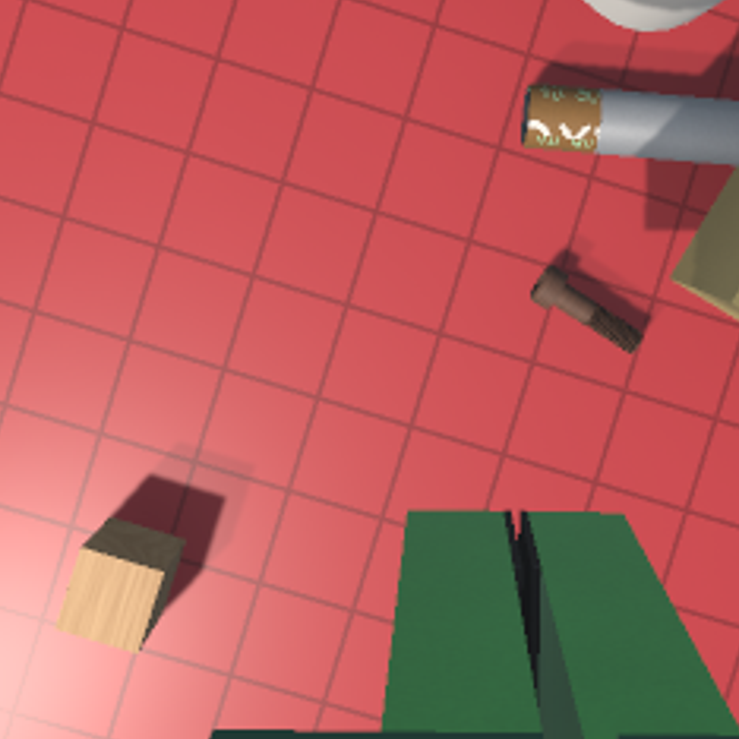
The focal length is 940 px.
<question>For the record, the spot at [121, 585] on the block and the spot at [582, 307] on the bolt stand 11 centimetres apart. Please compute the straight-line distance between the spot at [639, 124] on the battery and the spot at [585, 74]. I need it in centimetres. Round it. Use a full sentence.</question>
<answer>The 3D distance between the spot at [639, 124] on the battery and the spot at [585, 74] comes to 2 centimetres.</answer>
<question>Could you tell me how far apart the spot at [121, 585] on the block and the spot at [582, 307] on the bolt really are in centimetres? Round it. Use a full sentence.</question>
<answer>The 3D distance between the spot at [121, 585] on the block and the spot at [582, 307] on the bolt comes to 11 centimetres.</answer>
